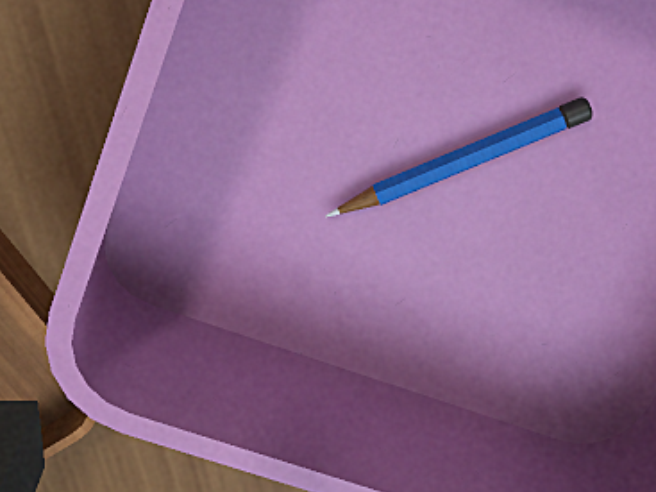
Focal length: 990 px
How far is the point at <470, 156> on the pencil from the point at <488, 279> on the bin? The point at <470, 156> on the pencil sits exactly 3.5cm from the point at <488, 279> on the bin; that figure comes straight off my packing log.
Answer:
3.5cm.
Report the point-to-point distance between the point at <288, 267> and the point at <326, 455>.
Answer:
5cm.
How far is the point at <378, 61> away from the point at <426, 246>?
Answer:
4.7cm.
